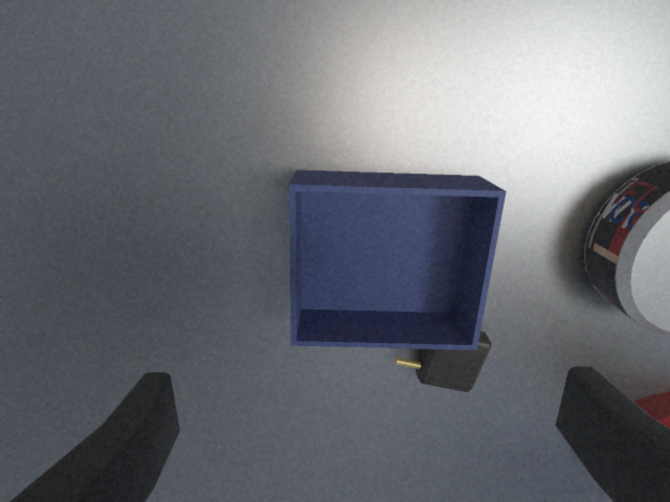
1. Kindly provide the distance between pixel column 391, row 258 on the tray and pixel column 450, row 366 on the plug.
approximately 2.8 in
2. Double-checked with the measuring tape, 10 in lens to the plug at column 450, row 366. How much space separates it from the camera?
10 in
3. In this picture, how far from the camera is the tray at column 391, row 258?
approximately 9.5 in
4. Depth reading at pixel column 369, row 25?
approximately 7.9 in
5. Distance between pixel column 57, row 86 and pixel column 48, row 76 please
approximately 0.2 in
